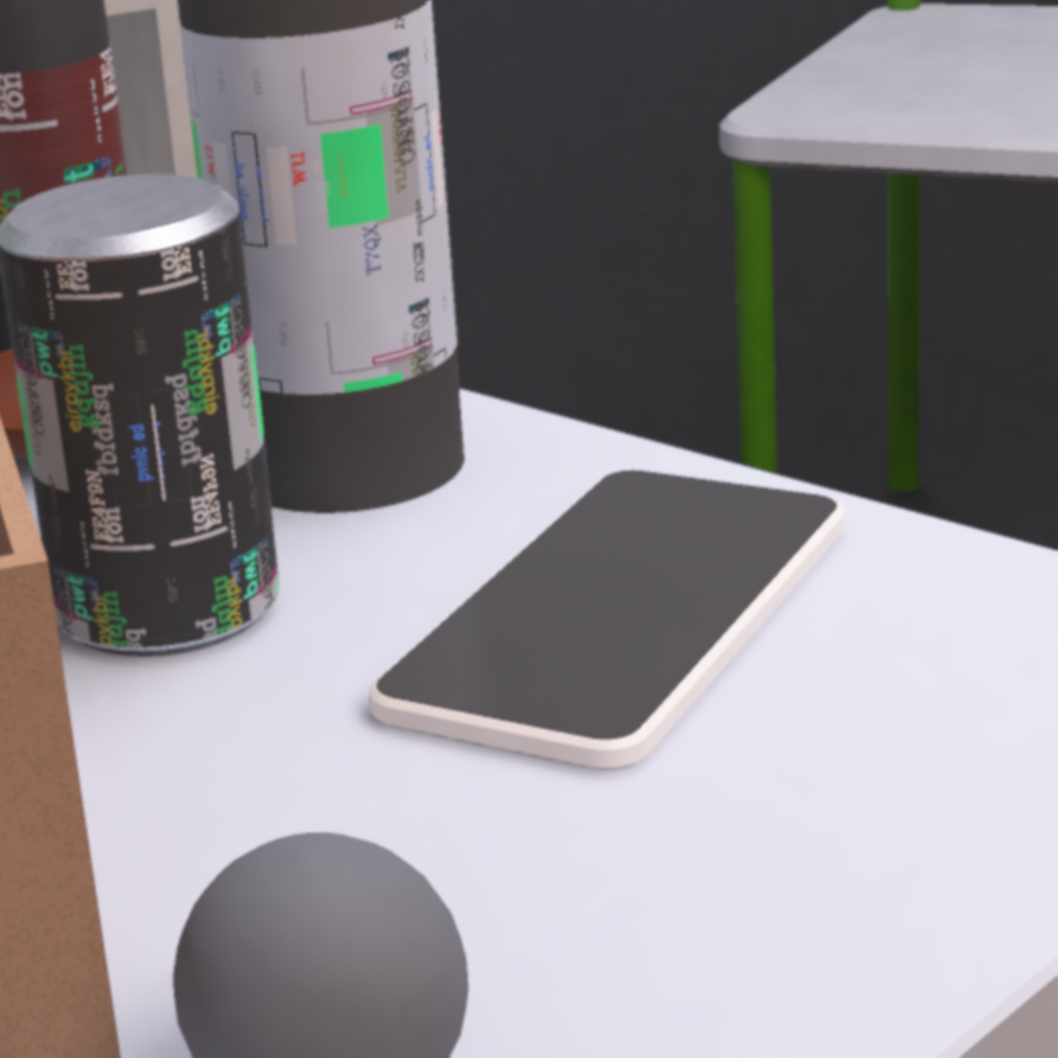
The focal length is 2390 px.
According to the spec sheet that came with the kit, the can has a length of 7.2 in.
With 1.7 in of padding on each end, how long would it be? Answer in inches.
10.6 in

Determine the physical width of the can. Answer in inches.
3.5 in

